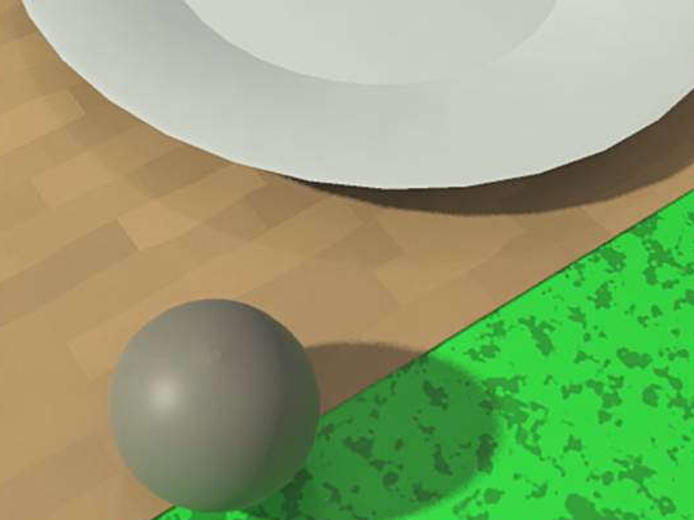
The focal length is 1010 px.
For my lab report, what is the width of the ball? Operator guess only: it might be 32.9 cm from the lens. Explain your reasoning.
Distance from the camera ~ 19.5 cm
Edge pixels: (108, 405), (319, 405)
Size in pixels = 319 - 108 = 211 px
True size = distance from the camera * size in pixels / focal length = 19.5 * 211 / 1010 = 4.1 cm
